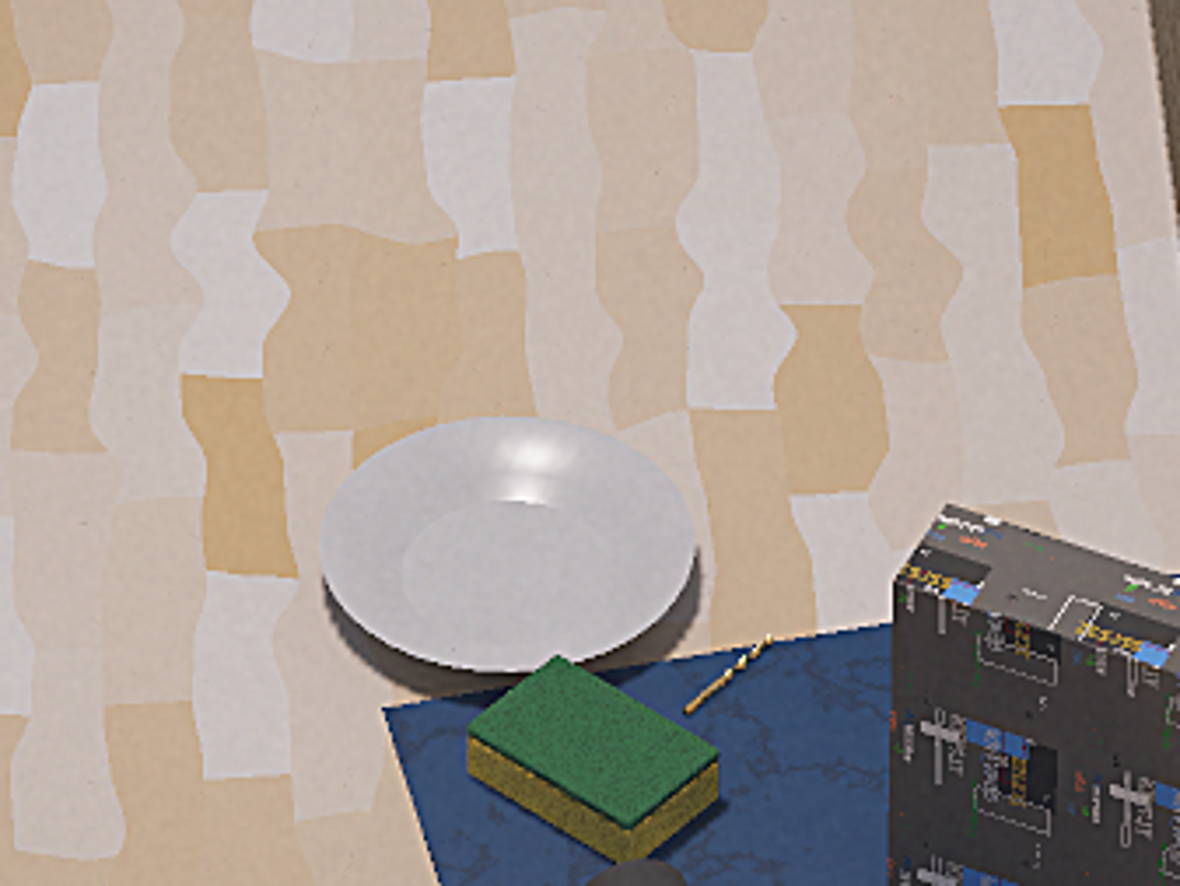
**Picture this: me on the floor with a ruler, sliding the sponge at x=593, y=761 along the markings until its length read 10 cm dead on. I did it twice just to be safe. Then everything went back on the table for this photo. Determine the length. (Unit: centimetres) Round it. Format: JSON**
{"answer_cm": 10}

